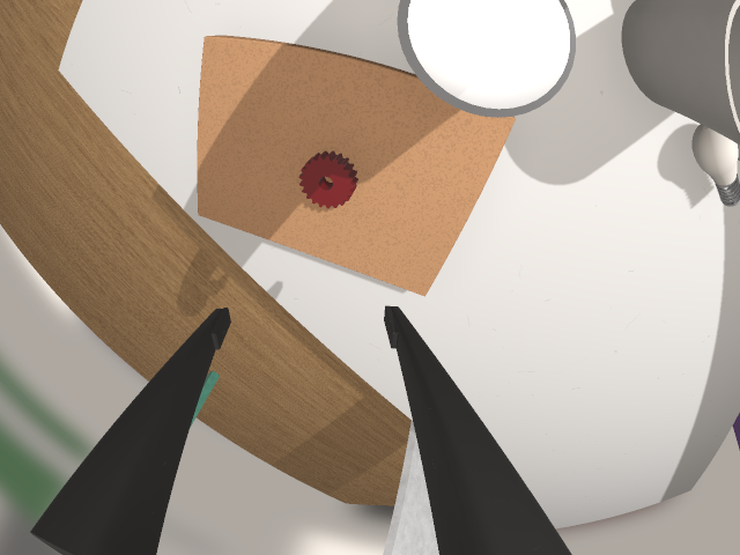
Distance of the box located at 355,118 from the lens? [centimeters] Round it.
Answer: Approx. 20 cm
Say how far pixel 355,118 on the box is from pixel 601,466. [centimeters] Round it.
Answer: Approx. 81 cm
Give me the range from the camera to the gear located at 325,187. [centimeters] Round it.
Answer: Approx. 23 cm
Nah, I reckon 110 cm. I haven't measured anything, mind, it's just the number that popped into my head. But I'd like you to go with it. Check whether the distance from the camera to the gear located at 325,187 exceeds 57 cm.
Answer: No
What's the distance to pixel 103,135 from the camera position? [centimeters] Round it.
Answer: Approx. 128 cm
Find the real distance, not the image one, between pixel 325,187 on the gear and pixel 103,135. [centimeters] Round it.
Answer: Approx. 192 cm
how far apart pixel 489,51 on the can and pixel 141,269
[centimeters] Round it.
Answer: Approx. 245 cm
